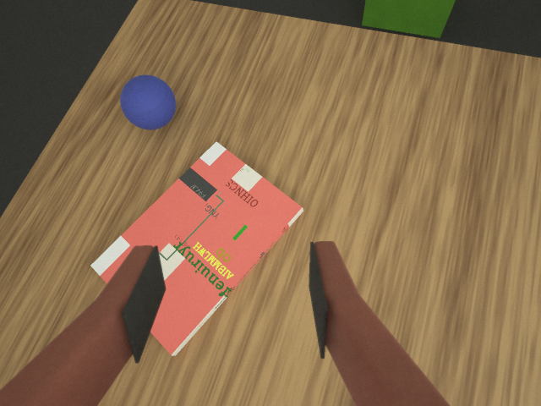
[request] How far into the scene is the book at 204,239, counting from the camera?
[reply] About 13.3in
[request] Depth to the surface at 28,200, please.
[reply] About 15.2in
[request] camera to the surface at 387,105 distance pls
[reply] About 15in
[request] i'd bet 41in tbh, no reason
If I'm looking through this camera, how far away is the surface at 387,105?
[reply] About 15in
